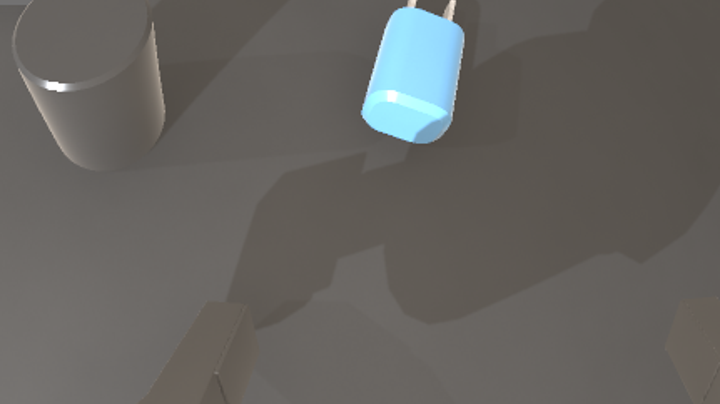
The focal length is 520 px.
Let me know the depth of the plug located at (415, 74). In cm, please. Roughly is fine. 13
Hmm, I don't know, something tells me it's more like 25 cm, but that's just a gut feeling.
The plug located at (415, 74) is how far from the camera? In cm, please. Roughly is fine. 13
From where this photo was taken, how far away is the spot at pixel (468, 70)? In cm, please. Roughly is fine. 16
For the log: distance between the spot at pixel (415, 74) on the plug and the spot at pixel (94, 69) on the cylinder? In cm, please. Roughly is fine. 8
